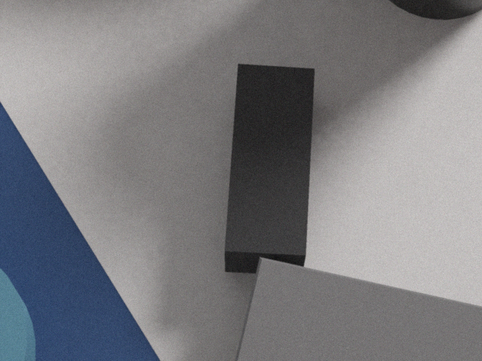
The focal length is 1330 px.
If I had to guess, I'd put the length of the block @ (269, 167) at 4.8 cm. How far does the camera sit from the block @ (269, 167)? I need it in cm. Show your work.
True span ≈ 6.4 cm
Opposite edges: (264, 257), (276, 66)
Span in the image = √((276 - 264)² + (257 - 66)²) = 191 px
Distance = focal length × true span / span in the image = 1330 × 6.4 / 191 = 44.6 cm
